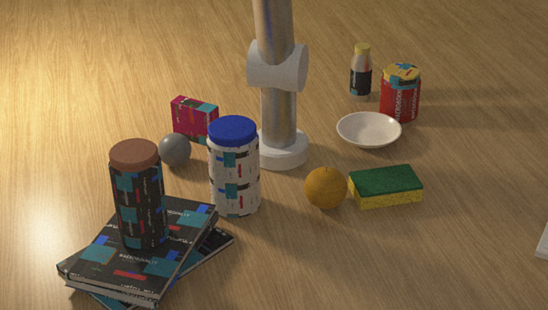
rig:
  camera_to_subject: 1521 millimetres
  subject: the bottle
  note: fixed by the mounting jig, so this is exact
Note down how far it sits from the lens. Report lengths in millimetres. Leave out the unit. 1521
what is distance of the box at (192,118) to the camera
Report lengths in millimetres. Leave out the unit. 1413
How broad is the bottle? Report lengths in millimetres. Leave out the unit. 42
